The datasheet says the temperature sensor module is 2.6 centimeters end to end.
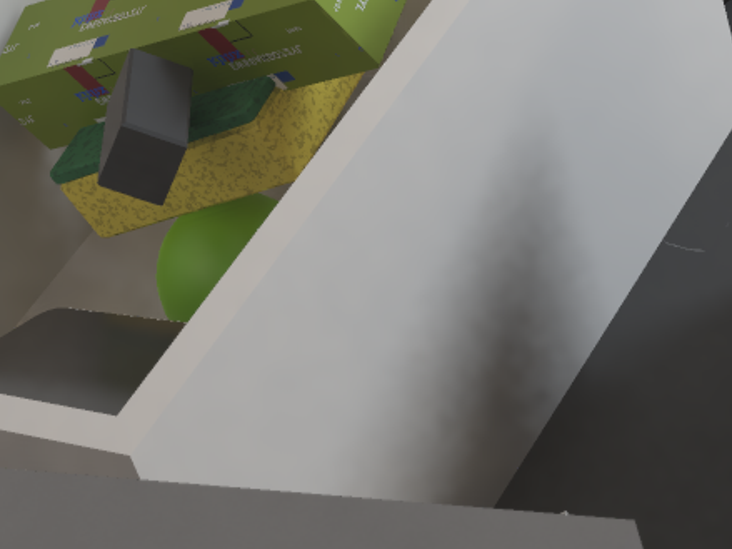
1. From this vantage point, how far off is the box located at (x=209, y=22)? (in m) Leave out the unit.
1.073
